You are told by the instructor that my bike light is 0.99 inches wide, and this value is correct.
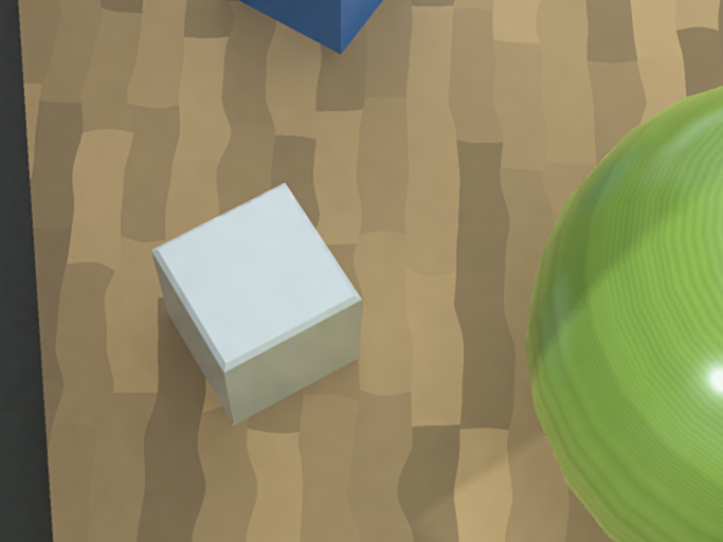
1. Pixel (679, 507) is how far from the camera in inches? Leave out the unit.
7.5
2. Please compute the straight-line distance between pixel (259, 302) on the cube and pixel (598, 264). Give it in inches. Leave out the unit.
2.4
